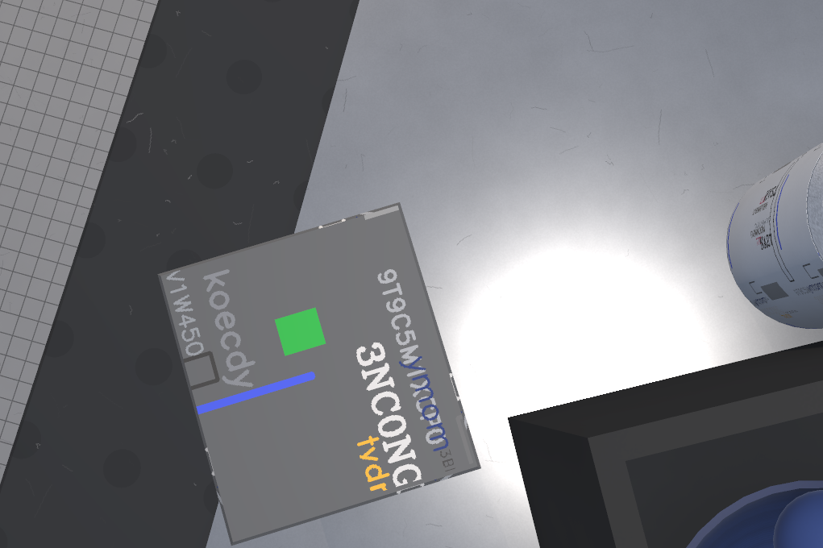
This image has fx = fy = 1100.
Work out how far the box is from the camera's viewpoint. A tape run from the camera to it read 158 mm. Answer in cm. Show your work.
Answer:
Distance from the camera ≈ 15.8 cm (given)
So the depth is 15.8 cm.
